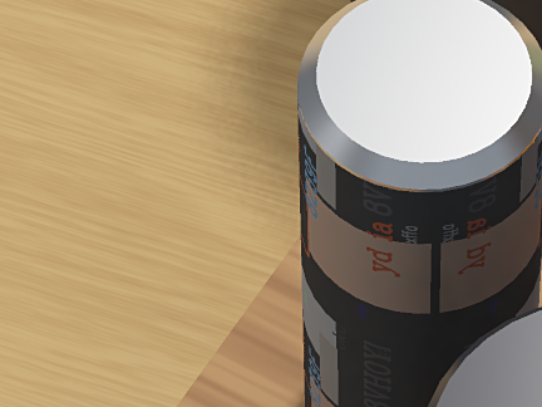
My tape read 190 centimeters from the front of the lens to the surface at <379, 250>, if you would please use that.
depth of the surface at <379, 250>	190 centimeters
